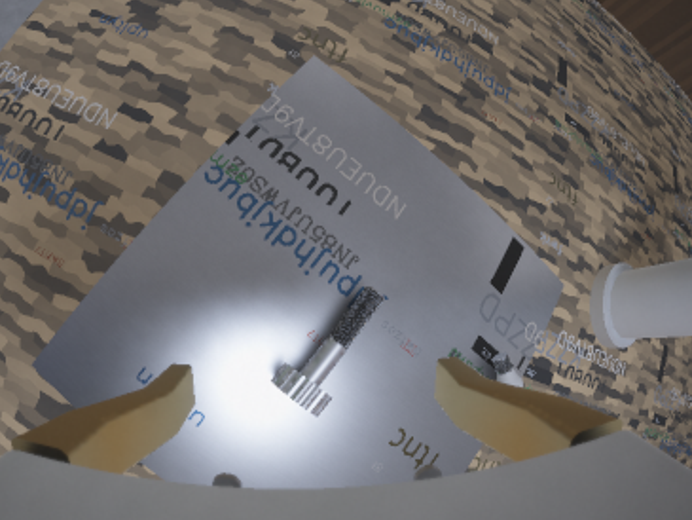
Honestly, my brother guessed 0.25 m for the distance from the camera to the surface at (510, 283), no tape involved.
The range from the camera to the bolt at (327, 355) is 0.25 m.
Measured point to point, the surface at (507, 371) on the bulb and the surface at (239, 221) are 0.24 m apart.
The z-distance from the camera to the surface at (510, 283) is 0.34 m.
